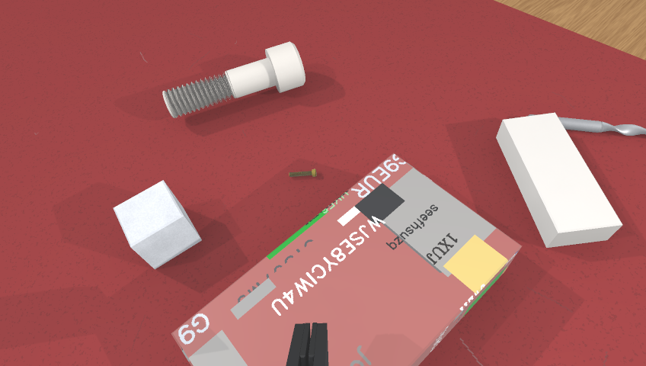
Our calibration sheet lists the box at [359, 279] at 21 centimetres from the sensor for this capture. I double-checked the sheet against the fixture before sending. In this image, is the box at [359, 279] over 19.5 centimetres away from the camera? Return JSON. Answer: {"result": true}
